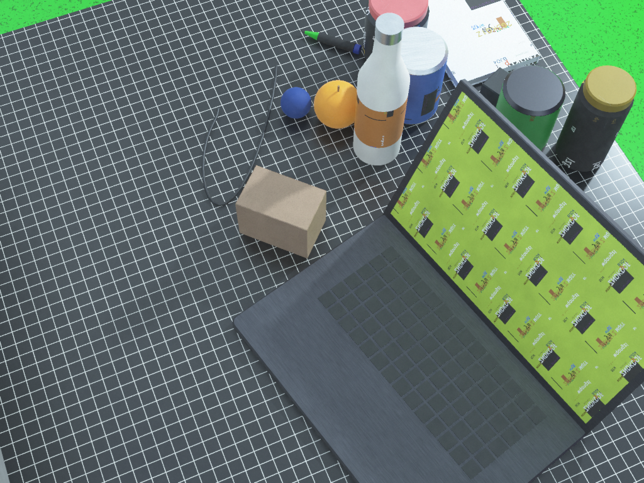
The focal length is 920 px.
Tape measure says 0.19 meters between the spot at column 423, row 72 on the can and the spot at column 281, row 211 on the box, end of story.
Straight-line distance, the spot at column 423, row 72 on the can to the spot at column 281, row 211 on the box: 0.19 meters.
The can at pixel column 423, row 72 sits 0.859 meters from the camera.
